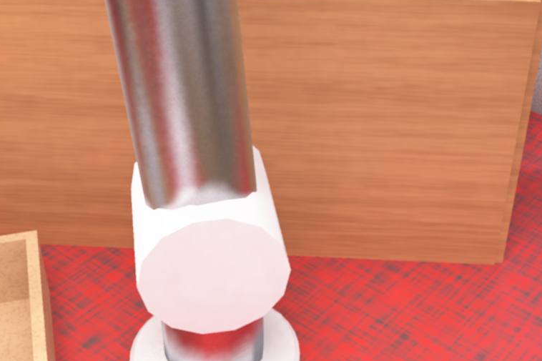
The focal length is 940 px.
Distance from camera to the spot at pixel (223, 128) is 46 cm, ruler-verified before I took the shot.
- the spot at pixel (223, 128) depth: 46 cm.
